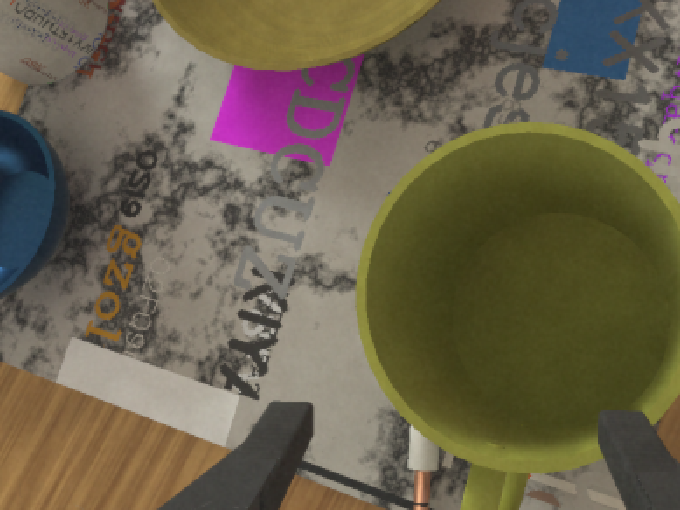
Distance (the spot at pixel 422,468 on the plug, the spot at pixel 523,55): 7.1 inches
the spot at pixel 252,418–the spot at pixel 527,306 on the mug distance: 5.2 inches
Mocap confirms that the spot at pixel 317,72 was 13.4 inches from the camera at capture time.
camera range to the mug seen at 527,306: 11.1 inches
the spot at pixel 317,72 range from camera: 13.4 inches
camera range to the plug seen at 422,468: 11 inches
